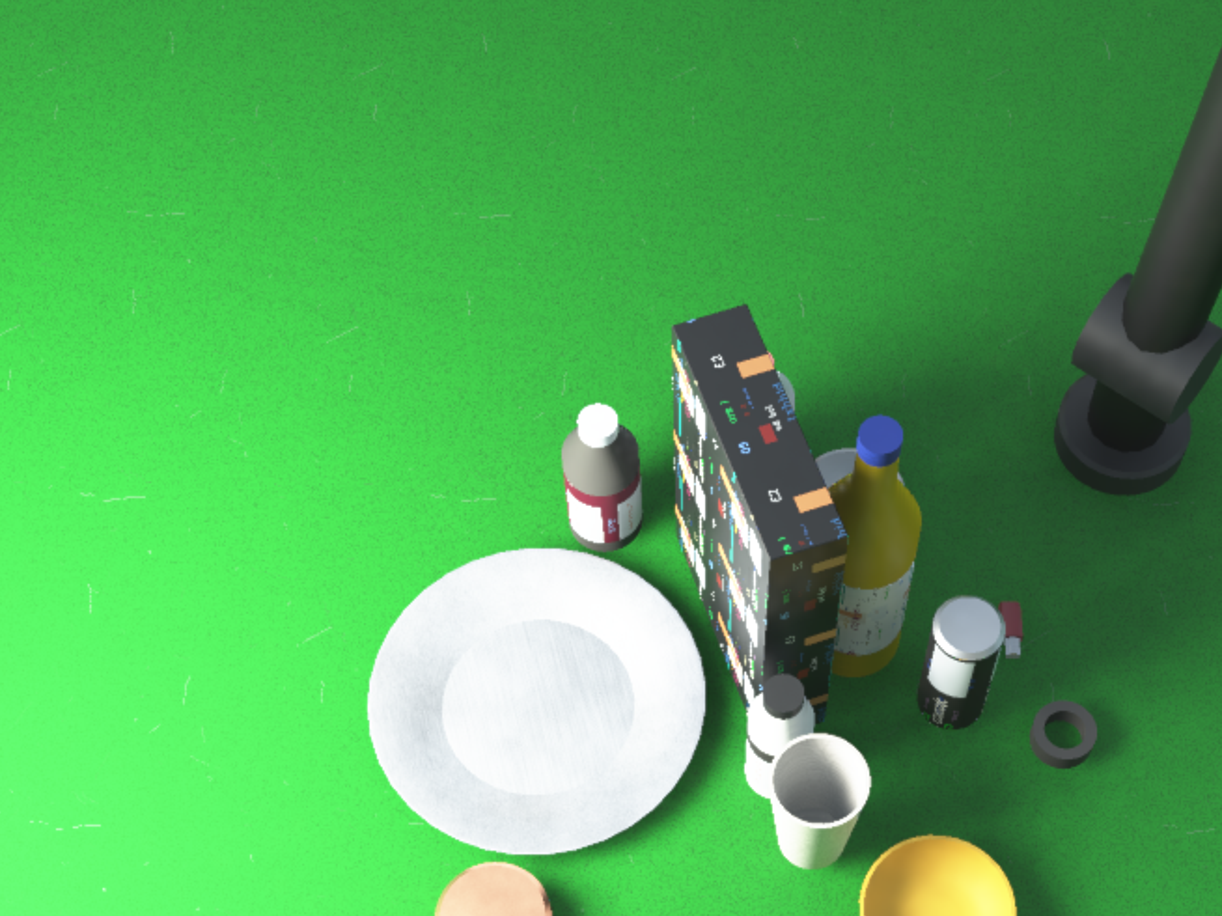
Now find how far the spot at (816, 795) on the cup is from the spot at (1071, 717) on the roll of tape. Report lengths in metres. approximately 0.21 m
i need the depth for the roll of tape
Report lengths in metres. approximately 1.64 m
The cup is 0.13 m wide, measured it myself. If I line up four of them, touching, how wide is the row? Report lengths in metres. 0.52 m
